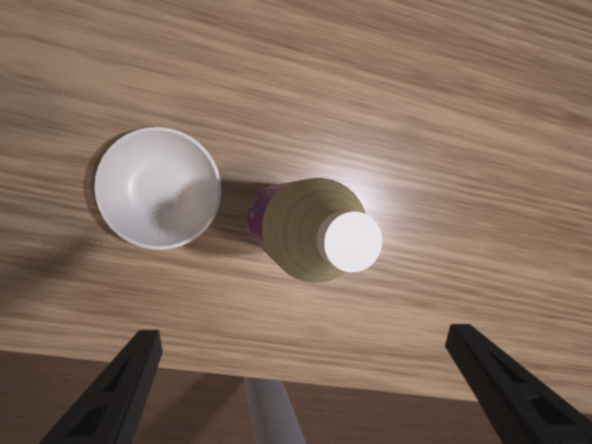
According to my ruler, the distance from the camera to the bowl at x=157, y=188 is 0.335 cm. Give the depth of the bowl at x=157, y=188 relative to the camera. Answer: It looks closer to 0.335 m, so I'd double-check that 0.335 cm.
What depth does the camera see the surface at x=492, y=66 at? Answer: Maybe 0.413 m.
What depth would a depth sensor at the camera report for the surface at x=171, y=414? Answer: Its depth is about 1.064 m.
